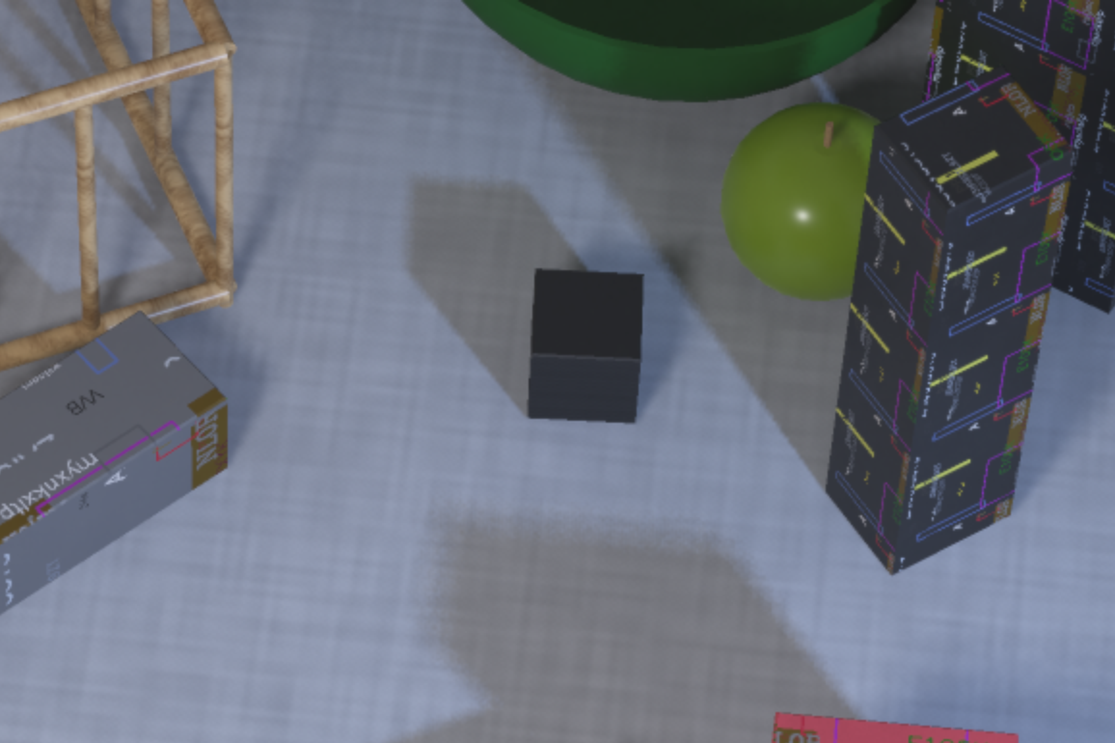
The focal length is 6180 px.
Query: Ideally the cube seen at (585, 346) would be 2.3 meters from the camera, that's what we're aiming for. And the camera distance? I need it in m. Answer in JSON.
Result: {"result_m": 1.95}
